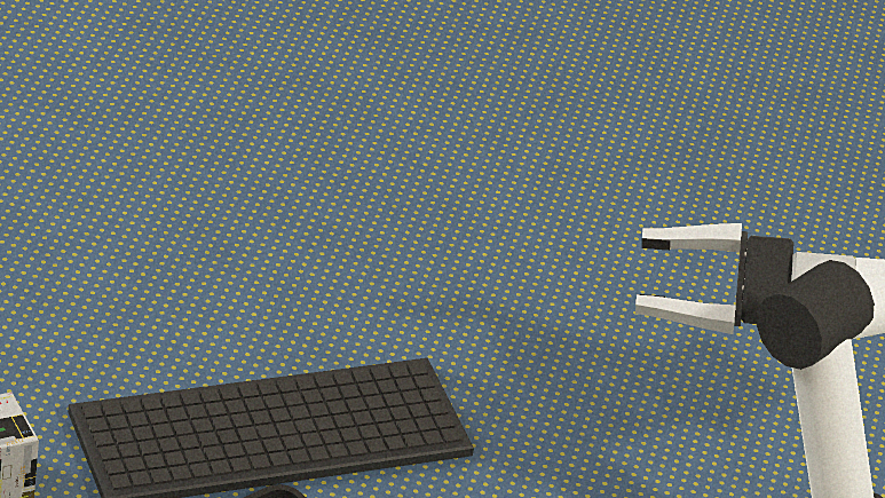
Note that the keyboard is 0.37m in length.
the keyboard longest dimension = 0.37m
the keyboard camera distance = 2.86m
